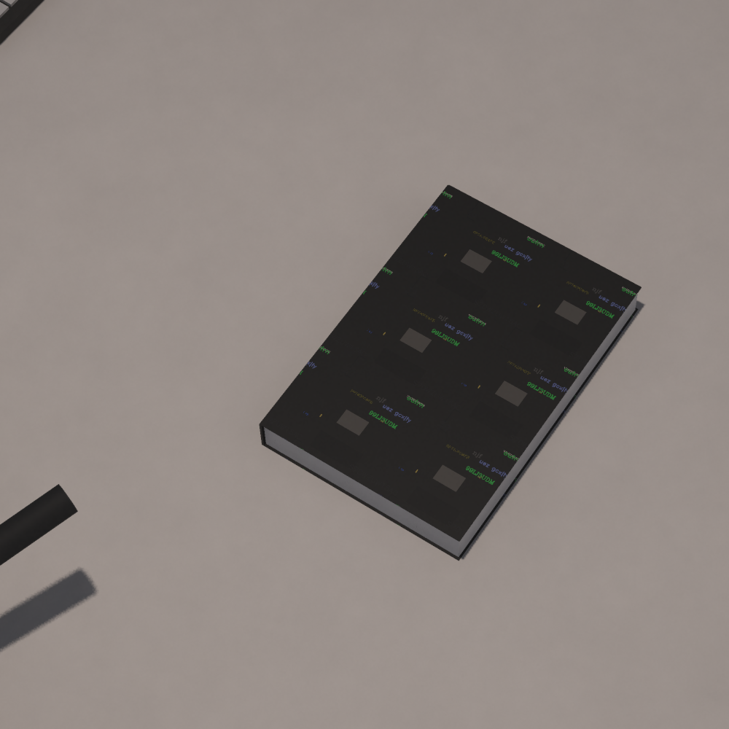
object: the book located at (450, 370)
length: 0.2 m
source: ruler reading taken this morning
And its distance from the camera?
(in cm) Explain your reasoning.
Physical span = 20.0 cm, as given
Endpoints: (354, 498), (542, 234)
Span in the image = √((542 - 354)² + (498 - 234)²) = 324 px
Focal length ≈ 2240 px
Depth = focal length · physical span / span in the image = 2240 · 20.0 / 324 = 138.3 cm
